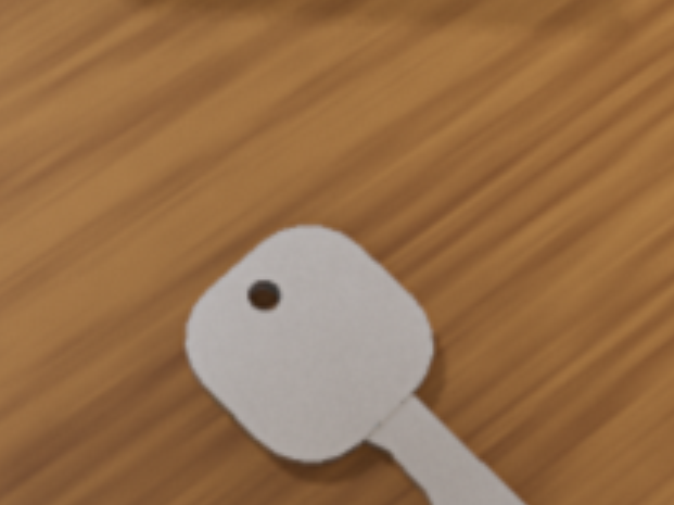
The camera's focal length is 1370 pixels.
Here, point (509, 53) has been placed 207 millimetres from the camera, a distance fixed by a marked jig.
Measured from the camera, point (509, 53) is 207 millimetres away.
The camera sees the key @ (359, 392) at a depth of 181 millimetres.
